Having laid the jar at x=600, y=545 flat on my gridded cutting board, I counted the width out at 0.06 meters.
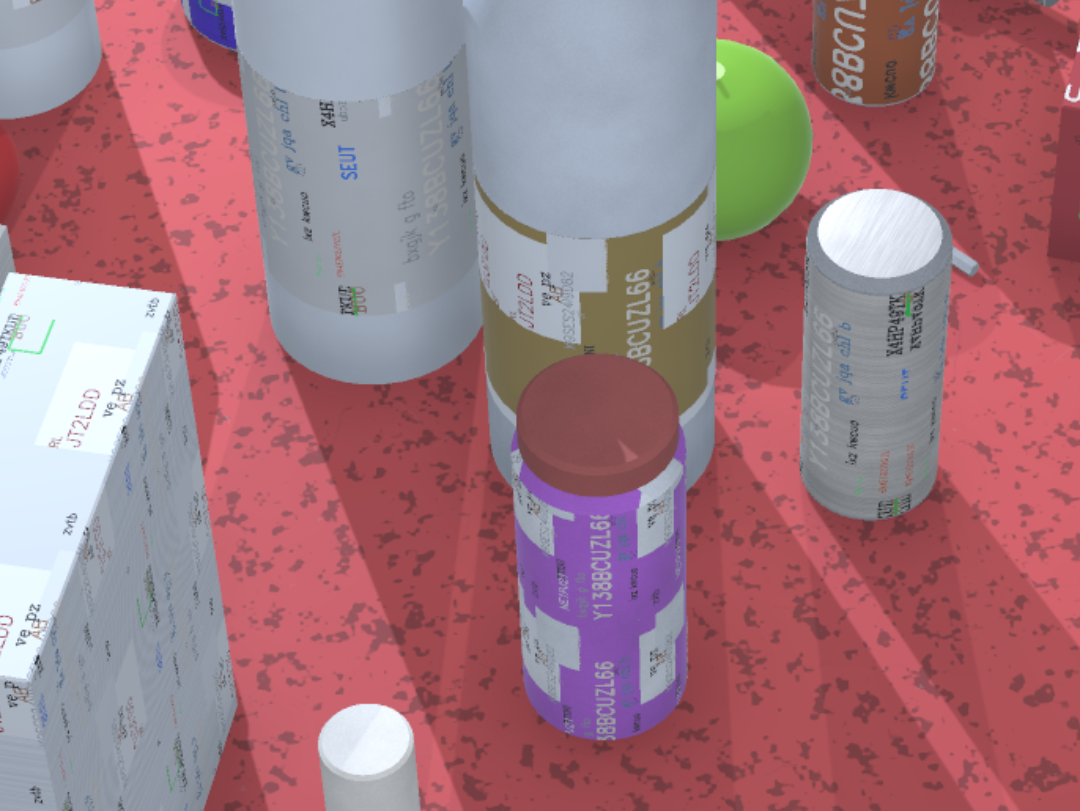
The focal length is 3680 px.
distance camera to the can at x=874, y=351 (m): 1.37
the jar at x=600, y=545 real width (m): 0.06
